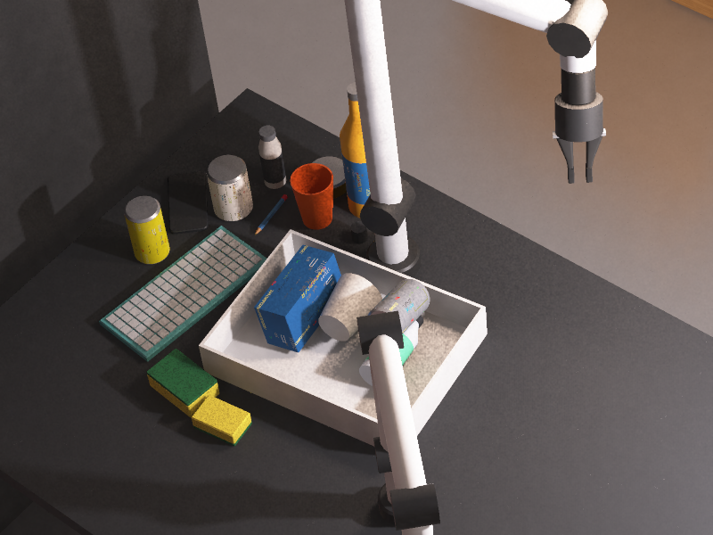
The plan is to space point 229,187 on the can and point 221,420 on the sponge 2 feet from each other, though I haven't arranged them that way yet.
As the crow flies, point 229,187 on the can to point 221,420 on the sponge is 1.6 feet.
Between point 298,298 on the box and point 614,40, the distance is 5.9 feet.
